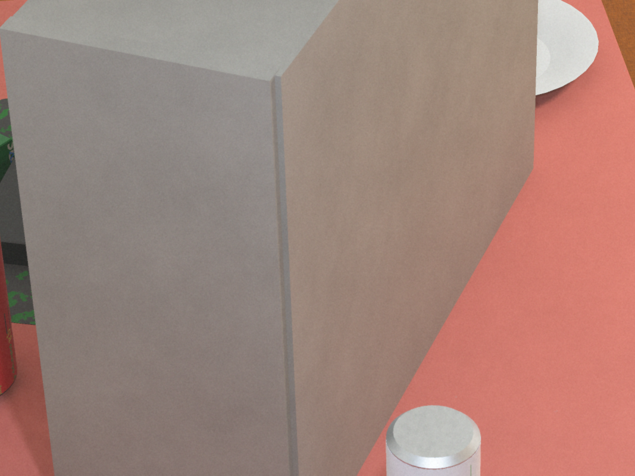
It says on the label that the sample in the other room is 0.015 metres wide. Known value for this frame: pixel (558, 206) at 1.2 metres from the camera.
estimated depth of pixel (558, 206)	1.2 metres
